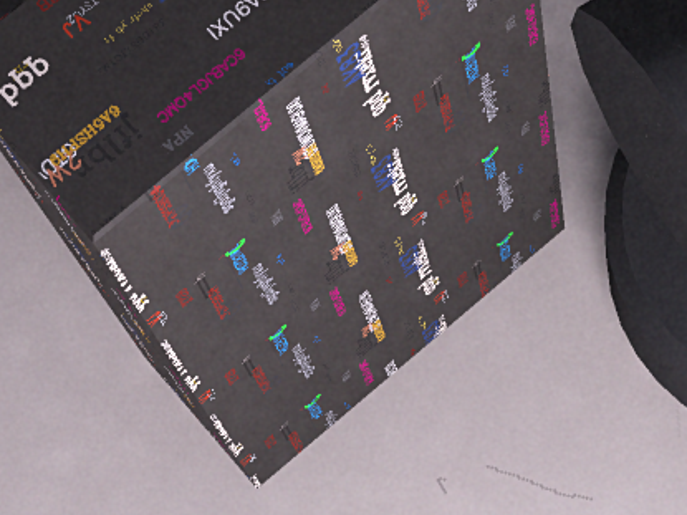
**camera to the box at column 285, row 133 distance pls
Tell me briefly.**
Around 46 cm.

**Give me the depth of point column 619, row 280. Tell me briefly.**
59 cm, roughly.

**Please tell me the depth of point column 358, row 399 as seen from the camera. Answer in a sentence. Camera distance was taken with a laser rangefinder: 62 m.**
Roughly 62 cm. The 62 m figure must have the wrong number or unit.

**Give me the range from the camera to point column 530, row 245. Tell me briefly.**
Roughly 62 cm.

